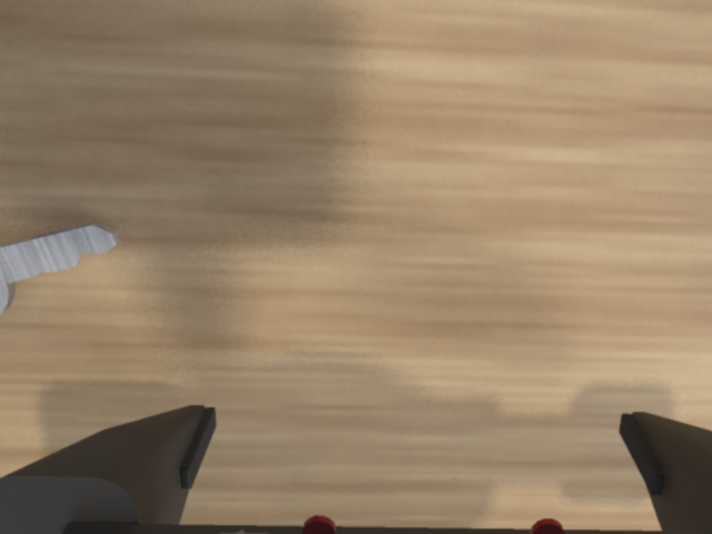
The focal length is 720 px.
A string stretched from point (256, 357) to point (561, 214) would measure 0.07 m.
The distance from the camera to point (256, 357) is 0.16 m.
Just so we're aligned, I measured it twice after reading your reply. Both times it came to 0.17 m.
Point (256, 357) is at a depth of 0.17 m.
